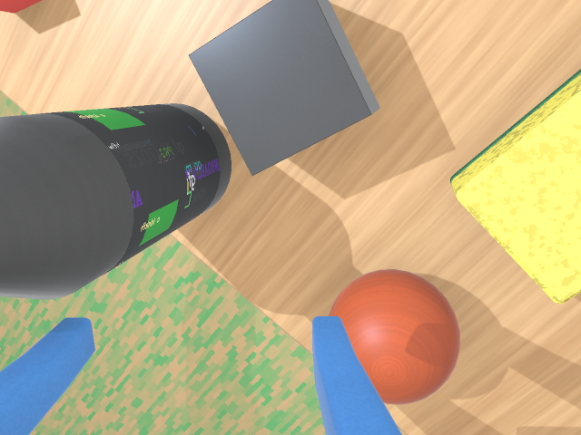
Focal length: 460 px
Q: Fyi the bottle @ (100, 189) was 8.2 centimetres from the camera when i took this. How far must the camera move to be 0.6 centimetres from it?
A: 7.6 centimetres
